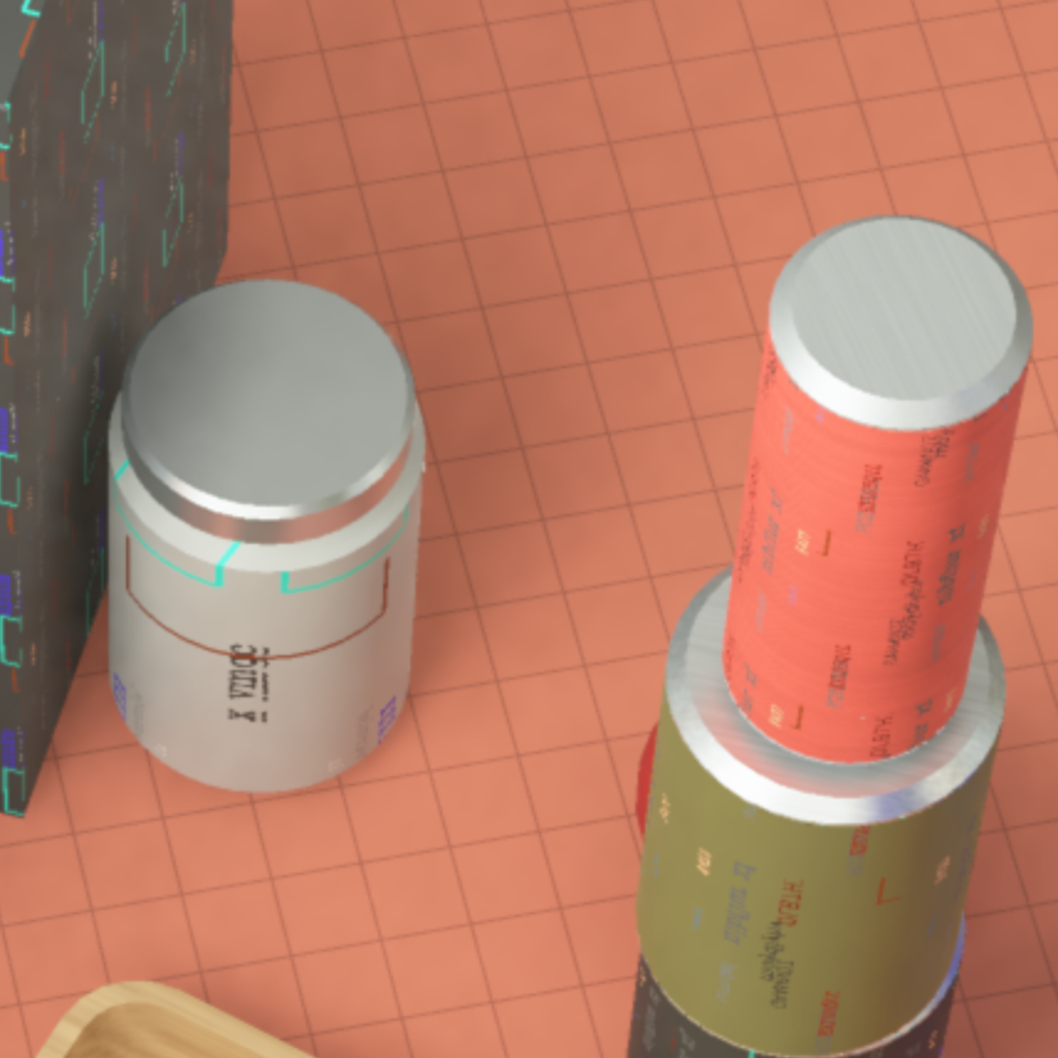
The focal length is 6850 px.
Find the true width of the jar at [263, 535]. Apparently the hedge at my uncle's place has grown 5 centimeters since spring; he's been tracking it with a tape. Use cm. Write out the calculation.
Distance from the camera: about 166.0 cm
Edge pixels: (110, 535), (418, 535)
Size in pixels = 418 - 110 = 308 px
Physical size = distance from the camera * size in pixels / focal length = 166.0 * 308 / 6850 = 7.5 cm
